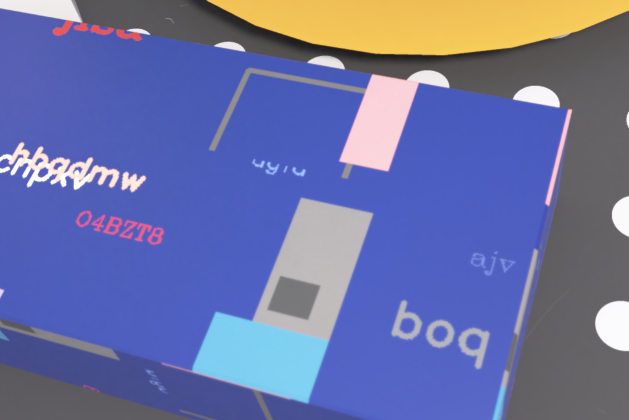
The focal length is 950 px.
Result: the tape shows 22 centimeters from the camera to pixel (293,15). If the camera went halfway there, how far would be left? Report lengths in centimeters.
11 centimeters.
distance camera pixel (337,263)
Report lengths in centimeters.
About 16.3 centimeters.
